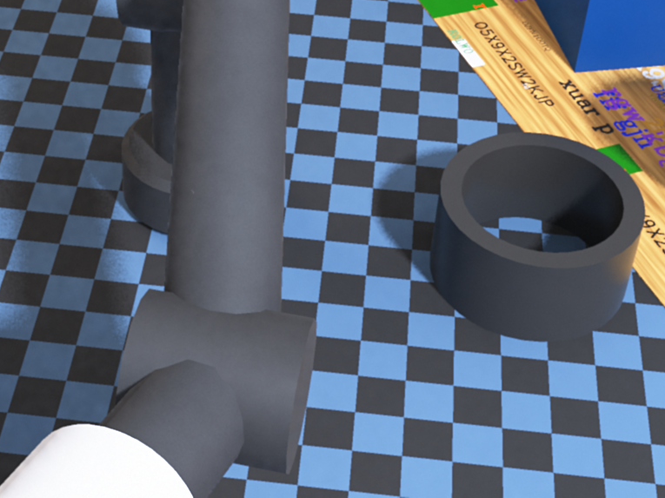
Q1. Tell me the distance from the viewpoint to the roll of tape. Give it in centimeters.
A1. 68.2 centimeters

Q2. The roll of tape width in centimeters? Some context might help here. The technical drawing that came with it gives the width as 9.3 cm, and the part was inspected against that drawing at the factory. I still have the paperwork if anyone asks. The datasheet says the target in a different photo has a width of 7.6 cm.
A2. 9.3 centimeters

